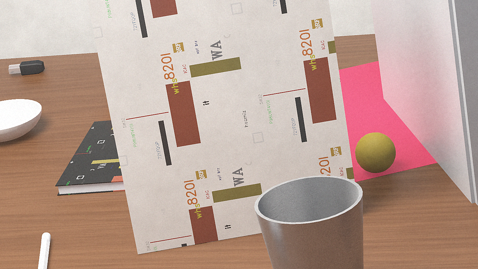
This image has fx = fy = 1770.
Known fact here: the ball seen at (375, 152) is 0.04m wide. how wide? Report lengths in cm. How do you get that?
Actual size = 4.0 cm, as given
No estimate is needed, so the answer is 4.0 cm.
